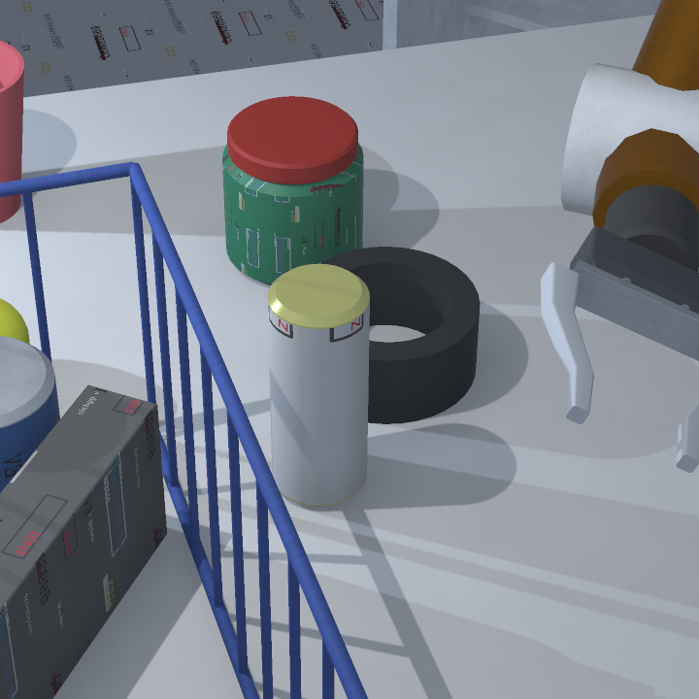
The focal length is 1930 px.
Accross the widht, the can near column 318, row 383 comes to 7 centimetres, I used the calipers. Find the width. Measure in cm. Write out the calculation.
Physical span ≈ 7.0 cm (given)
No estimate is needed, so the answer is 7.0 cm.
